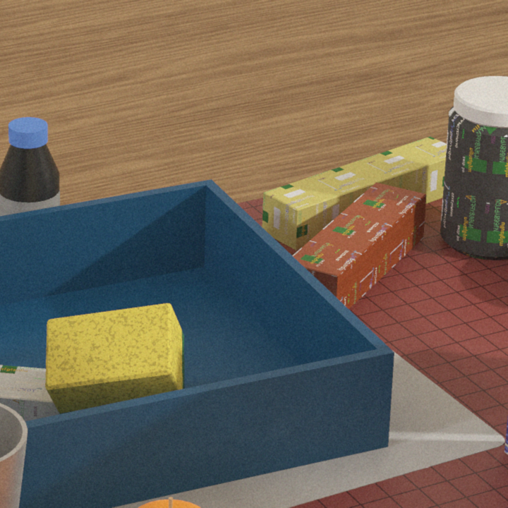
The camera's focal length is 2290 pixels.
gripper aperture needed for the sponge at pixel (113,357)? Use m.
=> approximately 0.06 m
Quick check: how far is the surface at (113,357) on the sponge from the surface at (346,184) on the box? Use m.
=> approximately 0.42 m
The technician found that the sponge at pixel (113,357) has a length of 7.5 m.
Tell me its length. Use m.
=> 7.5 m can't be right. It looks like about 0.09 m.
